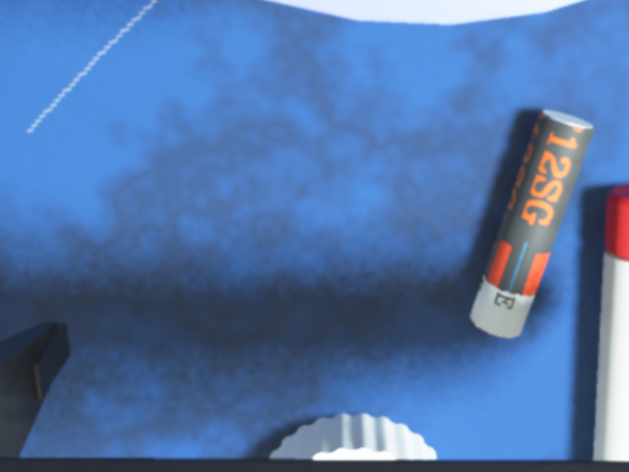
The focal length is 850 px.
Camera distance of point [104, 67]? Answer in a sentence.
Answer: I'd say 159 millimetres.
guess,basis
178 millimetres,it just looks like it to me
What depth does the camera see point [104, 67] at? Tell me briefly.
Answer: Approximately 159 millimetres.
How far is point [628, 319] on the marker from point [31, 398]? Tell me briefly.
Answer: Around 109 millimetres.
